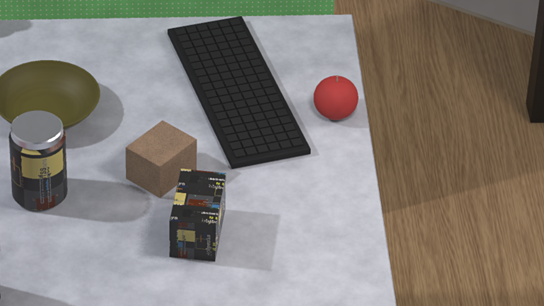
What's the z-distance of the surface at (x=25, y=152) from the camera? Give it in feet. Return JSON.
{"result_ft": 11.5}
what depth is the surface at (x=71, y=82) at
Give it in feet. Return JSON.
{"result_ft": 12.4}
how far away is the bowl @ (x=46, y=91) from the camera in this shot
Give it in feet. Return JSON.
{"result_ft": 12.4}
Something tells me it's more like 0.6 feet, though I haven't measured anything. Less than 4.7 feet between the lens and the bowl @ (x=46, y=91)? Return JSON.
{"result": false}
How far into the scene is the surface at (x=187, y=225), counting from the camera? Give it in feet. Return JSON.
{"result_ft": 11.4}
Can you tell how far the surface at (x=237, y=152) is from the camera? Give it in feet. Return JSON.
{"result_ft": 12}
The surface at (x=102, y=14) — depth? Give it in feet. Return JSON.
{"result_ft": 14.3}
